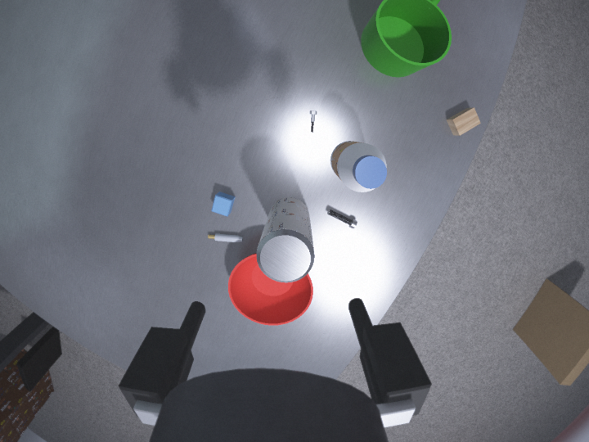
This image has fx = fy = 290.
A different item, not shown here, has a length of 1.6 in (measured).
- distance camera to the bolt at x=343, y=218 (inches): 14.7
